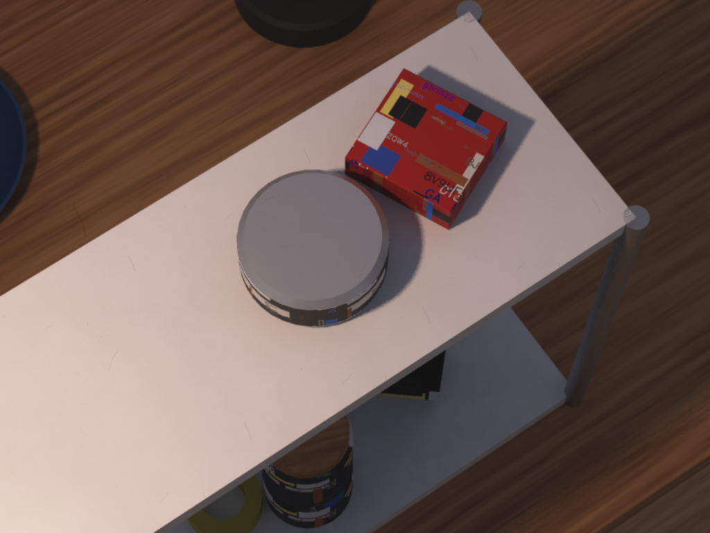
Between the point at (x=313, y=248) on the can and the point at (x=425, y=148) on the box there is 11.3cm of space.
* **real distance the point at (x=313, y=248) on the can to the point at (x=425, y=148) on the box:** 11.3cm
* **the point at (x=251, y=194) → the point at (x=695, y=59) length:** 65.8cm
